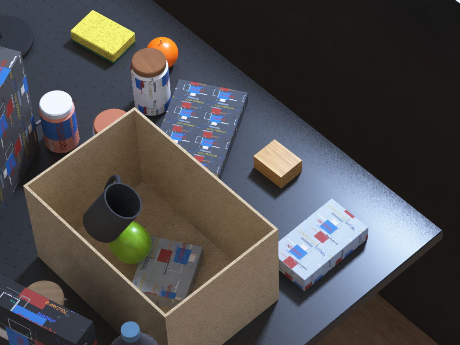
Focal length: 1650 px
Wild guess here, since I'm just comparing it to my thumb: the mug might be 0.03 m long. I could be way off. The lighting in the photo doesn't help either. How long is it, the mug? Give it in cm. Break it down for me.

Depth ≈ 293.2 cm
Opposite edges: (89, 234), (131, 188)
Size in pixels = √((131 − 89)² + (234 − 188)²) = 62 px
Actual size = depth × size in pixels ÷ focal length = 293.2 × 62 ÷ 1650 = 11.0 cm
